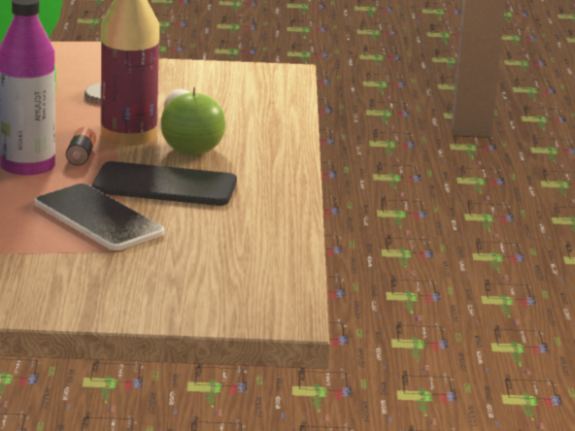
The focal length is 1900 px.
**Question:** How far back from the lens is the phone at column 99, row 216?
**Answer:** about 198 cm

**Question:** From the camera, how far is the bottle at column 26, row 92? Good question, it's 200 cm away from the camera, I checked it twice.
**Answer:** 200 cm

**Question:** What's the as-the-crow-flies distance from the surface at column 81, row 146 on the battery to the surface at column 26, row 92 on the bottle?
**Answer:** about 10 cm

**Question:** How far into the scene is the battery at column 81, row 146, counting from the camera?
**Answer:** about 206 cm

